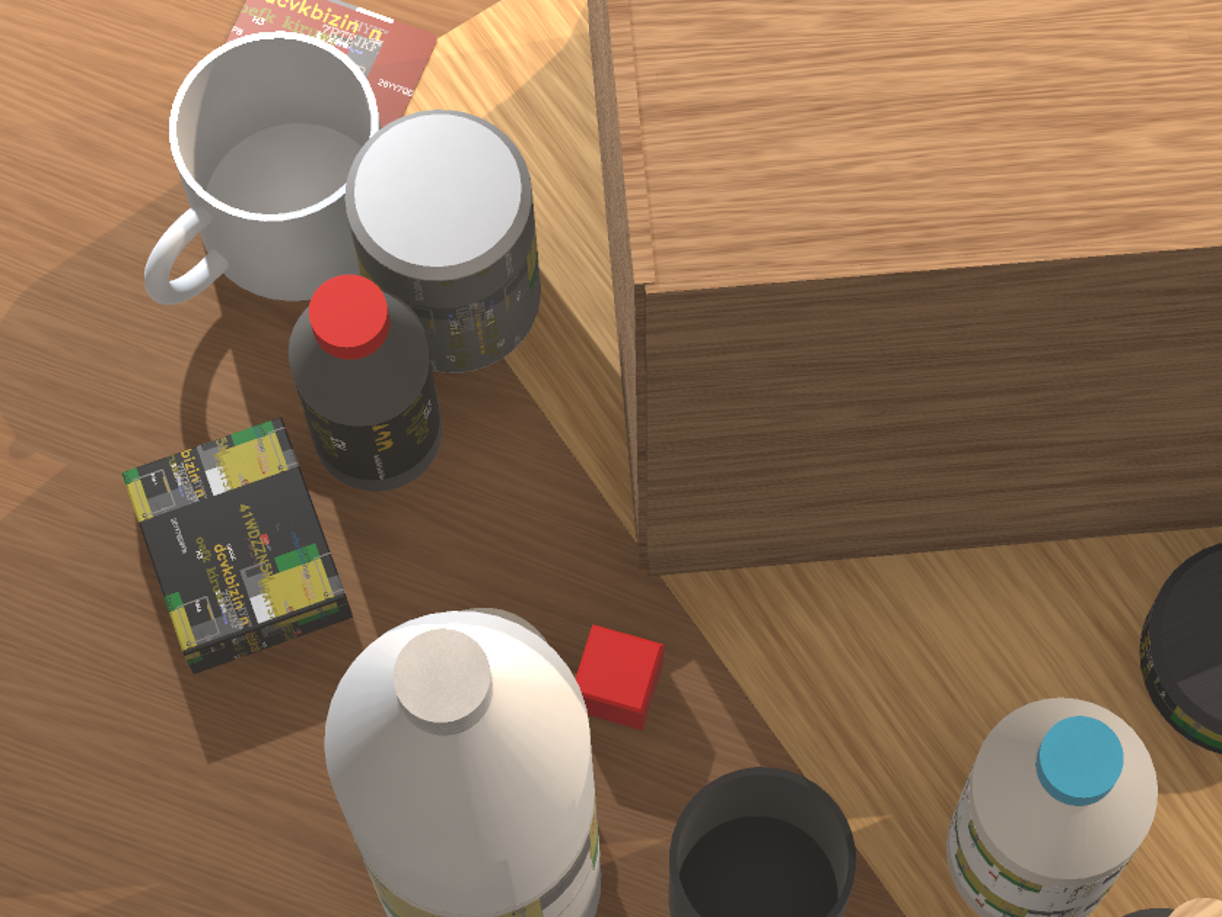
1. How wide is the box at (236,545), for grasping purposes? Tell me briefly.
6.8cm wide.
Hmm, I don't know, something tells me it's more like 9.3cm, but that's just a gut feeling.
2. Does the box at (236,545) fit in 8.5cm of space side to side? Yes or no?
yes
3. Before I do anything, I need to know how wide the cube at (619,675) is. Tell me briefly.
Around 3.2cm, I'd say.
